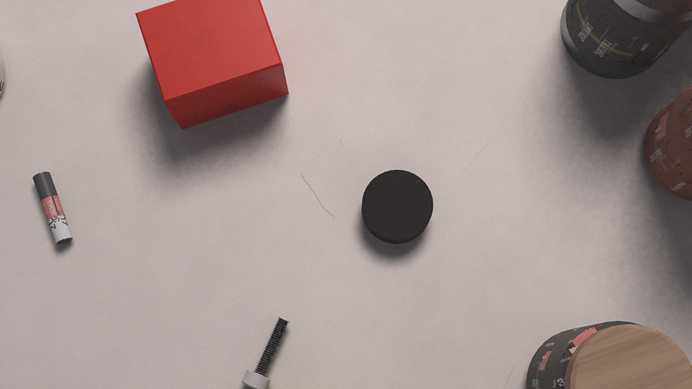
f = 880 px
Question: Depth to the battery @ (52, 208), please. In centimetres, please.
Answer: 52.3

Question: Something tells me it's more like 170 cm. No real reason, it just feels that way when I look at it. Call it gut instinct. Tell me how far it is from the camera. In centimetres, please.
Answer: 52.3

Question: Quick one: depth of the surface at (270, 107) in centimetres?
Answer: 54.7

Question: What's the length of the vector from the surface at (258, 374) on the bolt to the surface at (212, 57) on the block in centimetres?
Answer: 18.2

